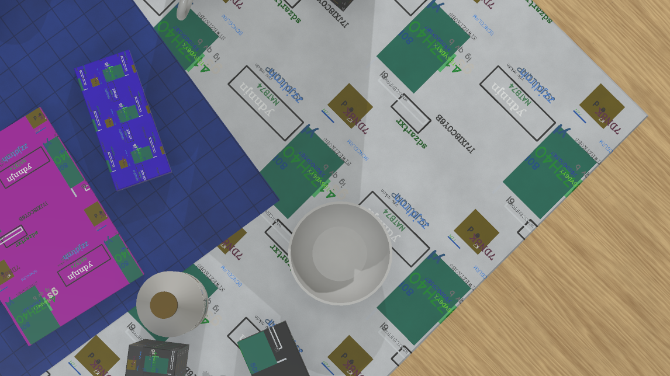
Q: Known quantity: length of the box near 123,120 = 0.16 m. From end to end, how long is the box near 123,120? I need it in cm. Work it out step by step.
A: Physical size = 16.0 cm (as stated)
No estimate is needed, so the answer is 16.0 cm.
